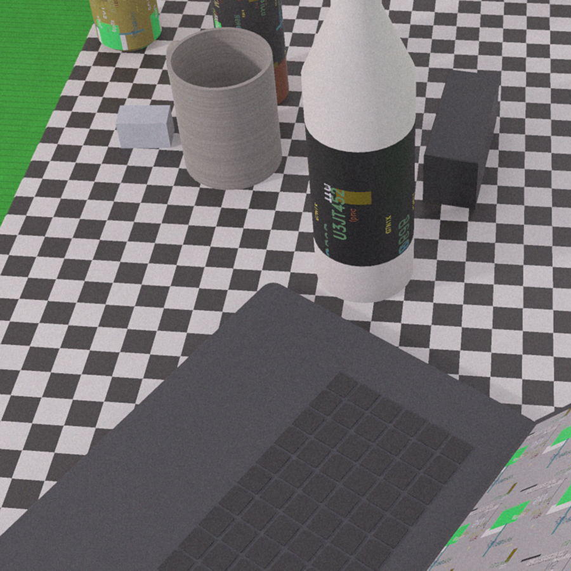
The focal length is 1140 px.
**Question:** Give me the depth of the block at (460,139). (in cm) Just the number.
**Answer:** 91

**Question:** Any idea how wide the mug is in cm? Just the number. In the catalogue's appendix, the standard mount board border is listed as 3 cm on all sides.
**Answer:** 8

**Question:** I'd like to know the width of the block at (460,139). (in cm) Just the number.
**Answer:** 5

